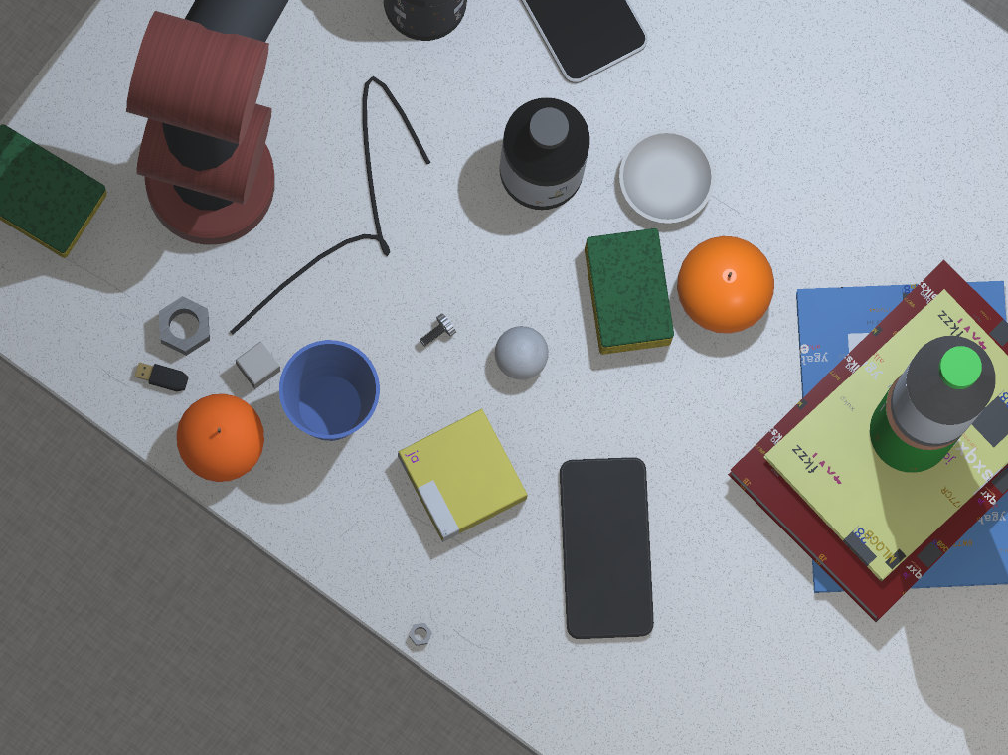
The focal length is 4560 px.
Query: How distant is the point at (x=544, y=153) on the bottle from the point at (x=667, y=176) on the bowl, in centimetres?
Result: 16
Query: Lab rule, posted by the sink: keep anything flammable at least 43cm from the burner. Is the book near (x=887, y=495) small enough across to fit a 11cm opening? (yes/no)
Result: No.
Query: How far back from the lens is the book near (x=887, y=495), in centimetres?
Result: 359
